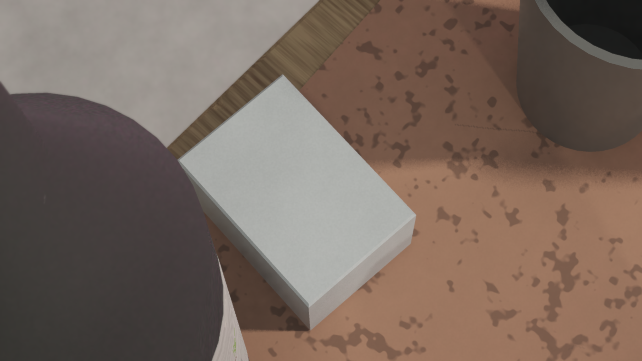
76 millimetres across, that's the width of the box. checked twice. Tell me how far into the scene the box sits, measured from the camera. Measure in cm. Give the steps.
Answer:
Physical span = 7.6 cm (from the question)
Opposite edges: (226, 120), (369, 279)
Apparent span = √((369 − 226)² + (279 − 120)²) = 214 px
Focal length ≈ 1370 px
Depth = focal length × physical span / apparent span = 1370 × 7.6 / 214 = 48.7 cm
